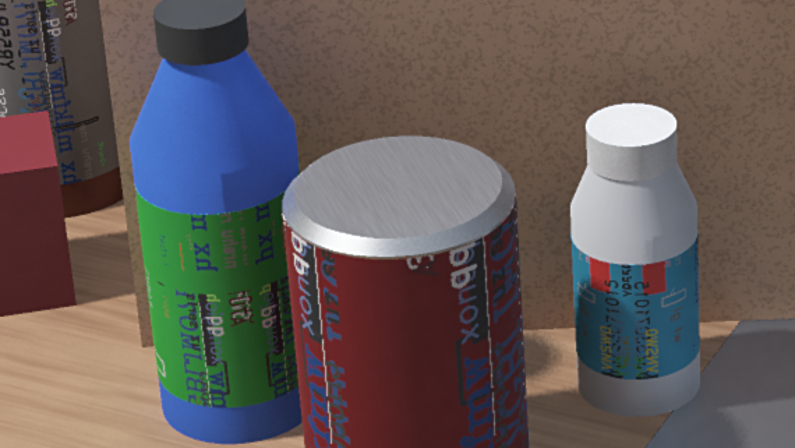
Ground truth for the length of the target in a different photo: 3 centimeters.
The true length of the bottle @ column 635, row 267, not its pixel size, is 11 centimeters.
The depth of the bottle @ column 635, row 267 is 96 centimeters.
